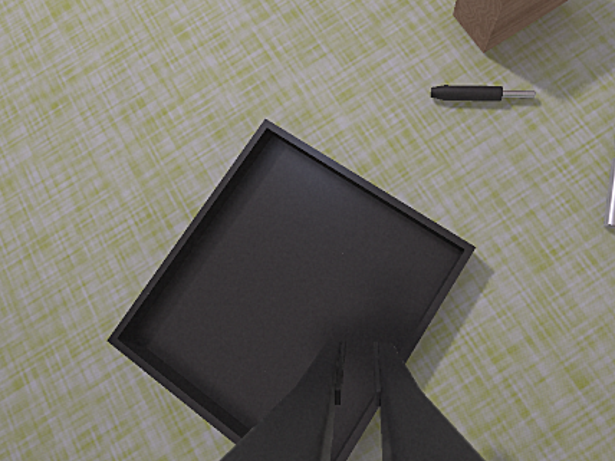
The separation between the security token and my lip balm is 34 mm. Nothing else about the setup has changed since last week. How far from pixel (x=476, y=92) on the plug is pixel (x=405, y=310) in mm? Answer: around 122 mm
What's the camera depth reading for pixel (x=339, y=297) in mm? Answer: around 204 mm
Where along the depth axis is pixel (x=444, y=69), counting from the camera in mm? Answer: around 210 mm
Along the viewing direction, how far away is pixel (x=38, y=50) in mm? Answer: around 269 mm
